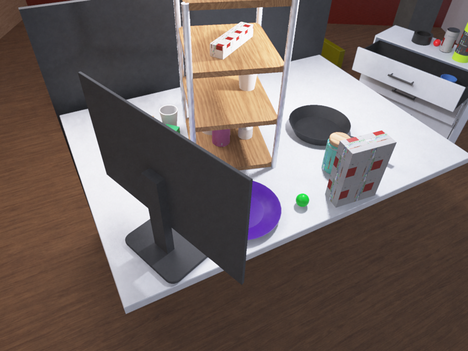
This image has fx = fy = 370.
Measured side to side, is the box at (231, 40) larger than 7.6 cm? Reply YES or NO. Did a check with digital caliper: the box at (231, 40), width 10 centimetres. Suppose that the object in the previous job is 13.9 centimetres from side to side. YES.
